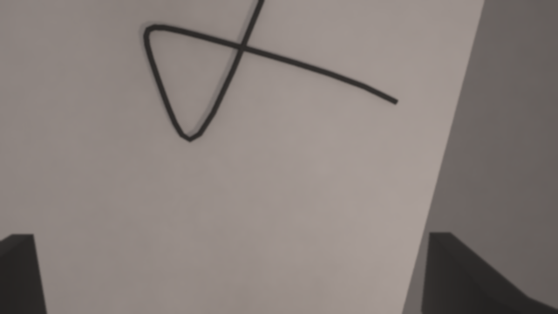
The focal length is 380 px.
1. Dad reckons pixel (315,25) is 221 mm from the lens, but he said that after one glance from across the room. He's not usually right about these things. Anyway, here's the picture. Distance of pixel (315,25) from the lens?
It's 295 mm away.
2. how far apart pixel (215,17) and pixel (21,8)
About 141 mm apart.
